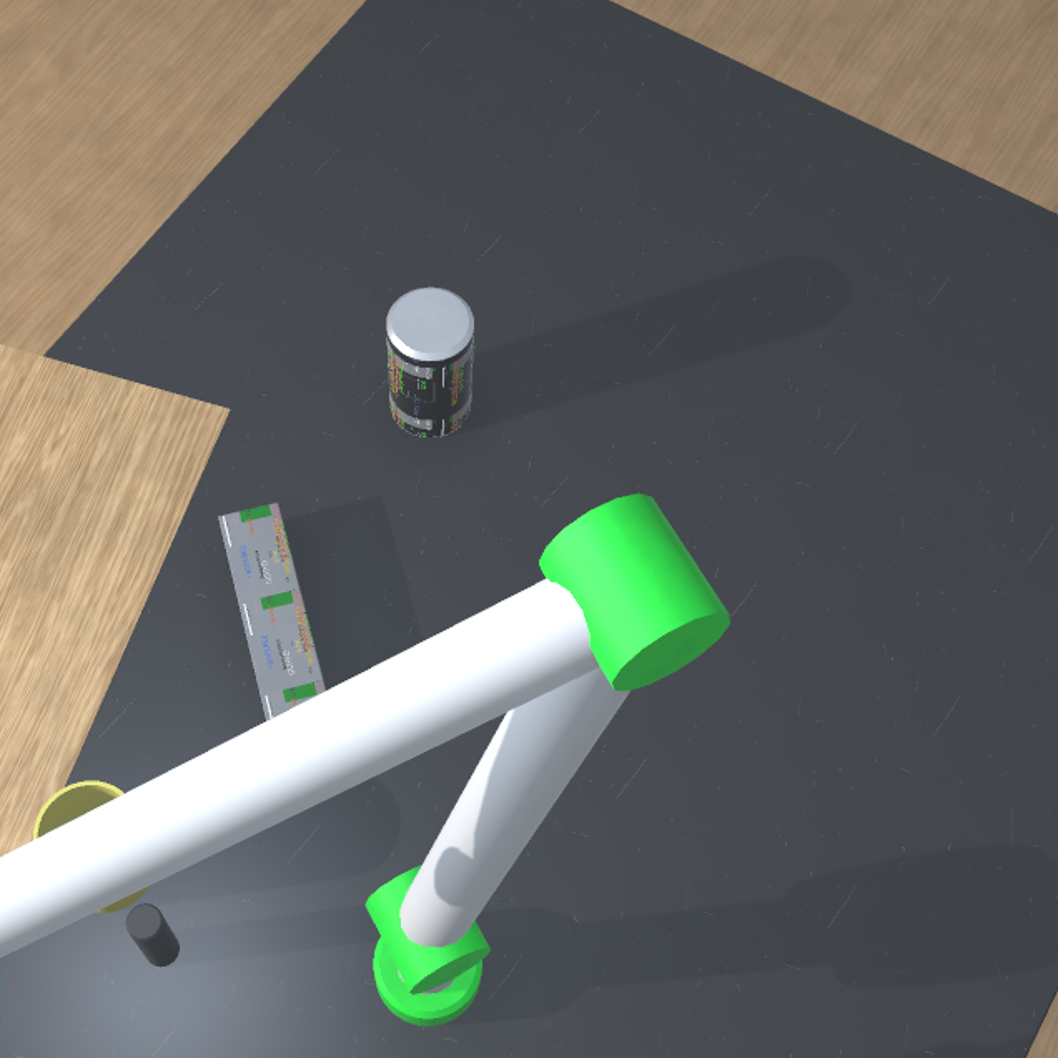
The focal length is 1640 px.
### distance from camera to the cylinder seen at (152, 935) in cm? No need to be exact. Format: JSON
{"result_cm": 106}

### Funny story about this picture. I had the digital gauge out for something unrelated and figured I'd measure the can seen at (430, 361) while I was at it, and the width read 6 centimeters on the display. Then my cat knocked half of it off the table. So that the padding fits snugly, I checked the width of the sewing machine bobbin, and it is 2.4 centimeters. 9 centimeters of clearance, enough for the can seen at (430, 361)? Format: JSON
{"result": true}

